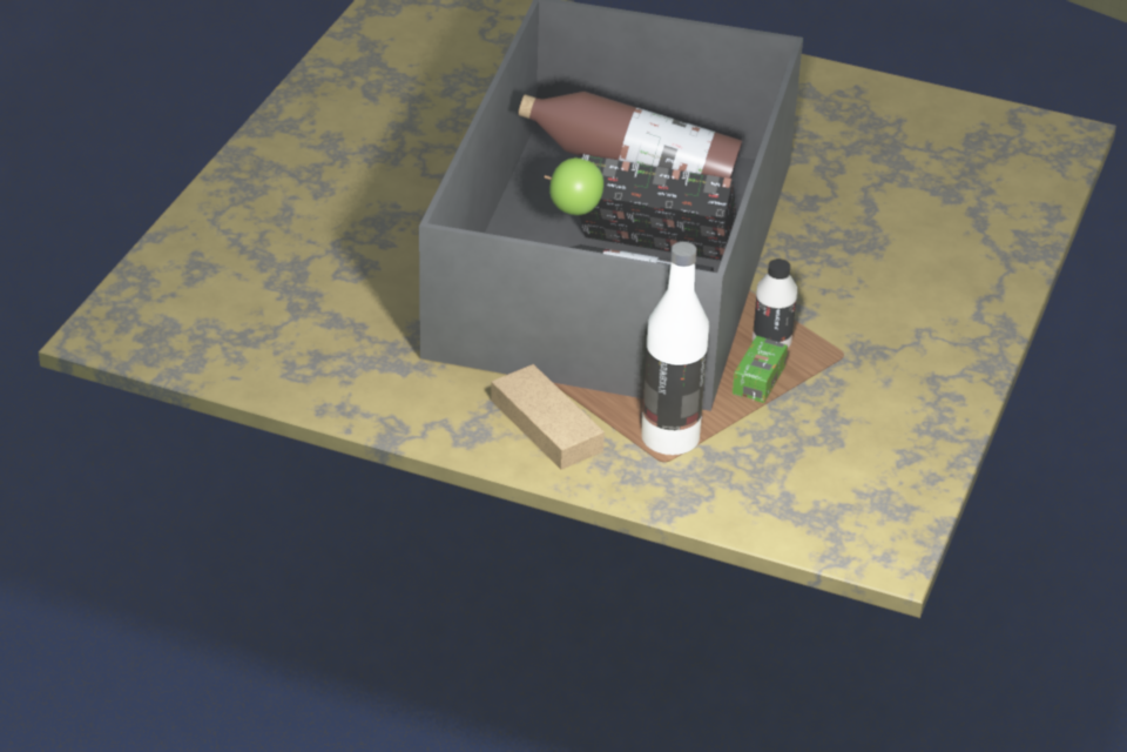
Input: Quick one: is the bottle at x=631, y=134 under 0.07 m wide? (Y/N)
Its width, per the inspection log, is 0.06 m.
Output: Y
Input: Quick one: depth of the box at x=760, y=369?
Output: 2.62 m
